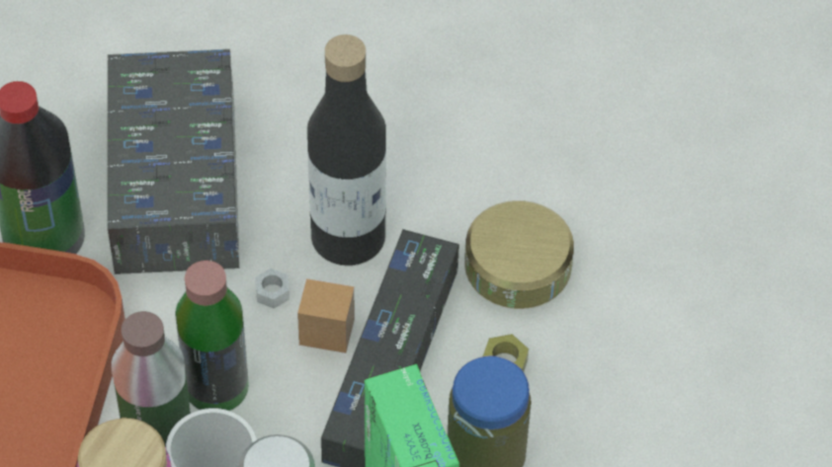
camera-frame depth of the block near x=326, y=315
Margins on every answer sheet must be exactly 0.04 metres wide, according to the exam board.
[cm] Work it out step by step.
Real span ~ 4.5 cm
Edge pixels: (297, 311), (354, 320)
Span in pixels = sqrt((354 - 297)**2 + (320 - 311)**2) = 58 px
Focal length ~ 2490 px
Depth = focal length * real span / span in pixels = 2490 * 4.5 / 58 = 193.2 cm
